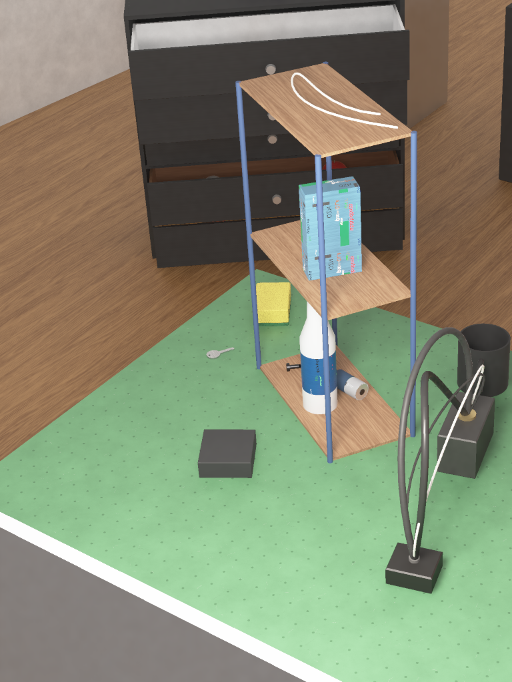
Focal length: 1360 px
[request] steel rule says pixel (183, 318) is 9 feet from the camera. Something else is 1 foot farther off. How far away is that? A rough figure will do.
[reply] Going by the figure you gave, it's 10 feet.
